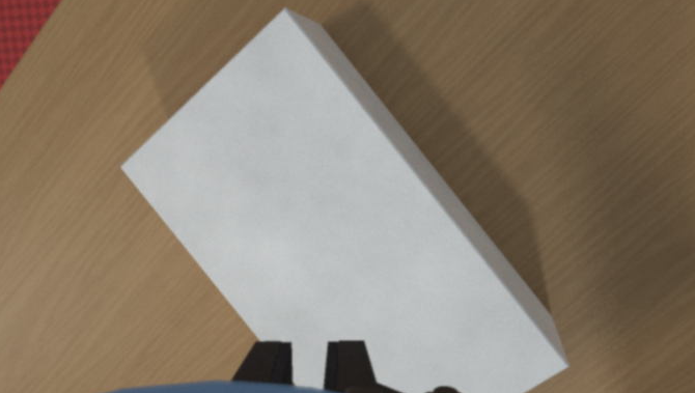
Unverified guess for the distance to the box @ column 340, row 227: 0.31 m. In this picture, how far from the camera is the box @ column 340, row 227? 0.237 m
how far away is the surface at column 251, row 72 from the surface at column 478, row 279 0.125 m
